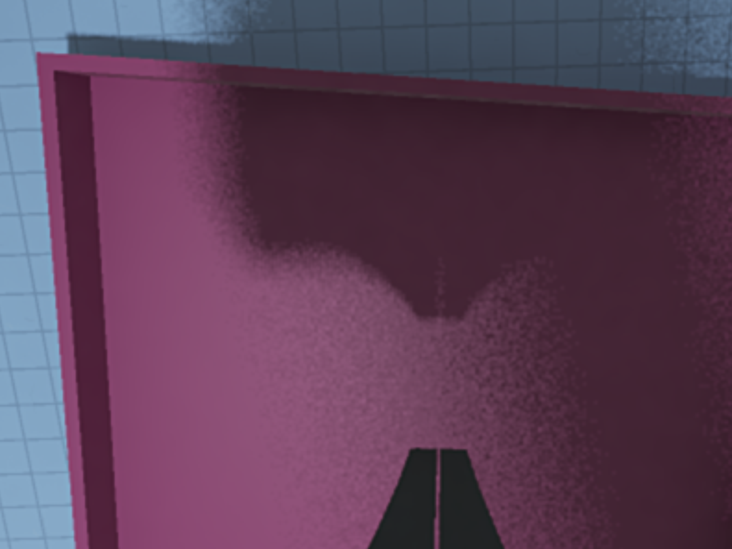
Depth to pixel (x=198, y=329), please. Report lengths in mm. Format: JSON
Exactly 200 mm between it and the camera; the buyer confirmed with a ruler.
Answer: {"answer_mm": 200}
